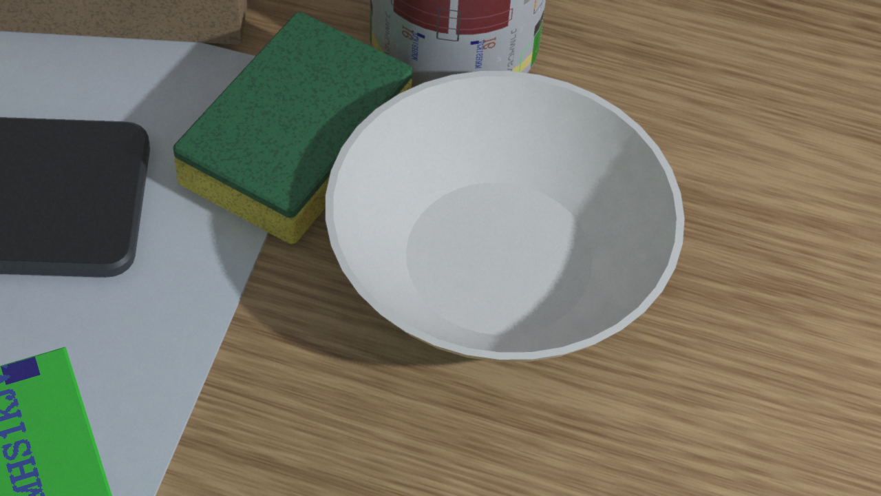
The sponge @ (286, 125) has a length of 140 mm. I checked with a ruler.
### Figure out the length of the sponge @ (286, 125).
140 mm.

